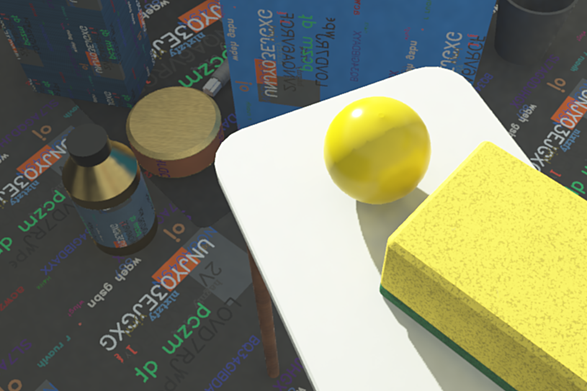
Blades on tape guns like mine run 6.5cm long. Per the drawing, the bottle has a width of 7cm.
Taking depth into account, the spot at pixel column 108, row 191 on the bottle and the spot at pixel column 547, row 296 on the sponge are 47cm apart.
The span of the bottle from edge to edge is 7cm.
